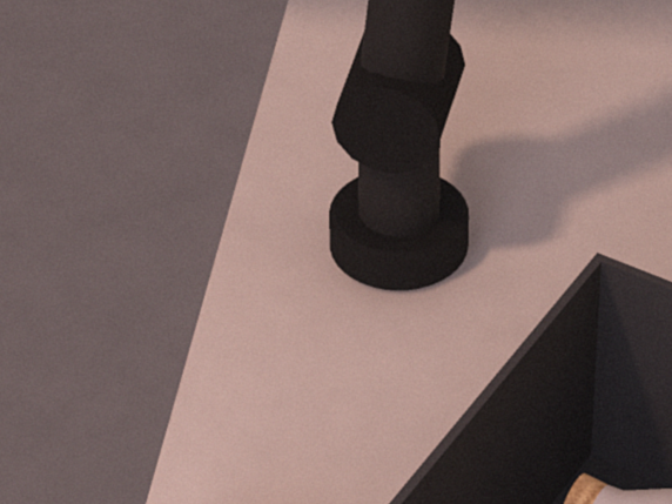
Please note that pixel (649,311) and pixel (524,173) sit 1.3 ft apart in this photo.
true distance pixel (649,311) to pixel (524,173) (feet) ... 1.3
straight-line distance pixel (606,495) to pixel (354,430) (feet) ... 1.1
